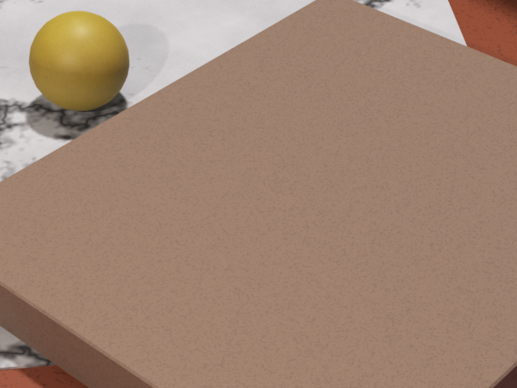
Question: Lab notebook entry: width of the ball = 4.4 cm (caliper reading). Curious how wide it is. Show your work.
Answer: True size = 4.4 cm (your figure)
So the width is 4.4 cm.
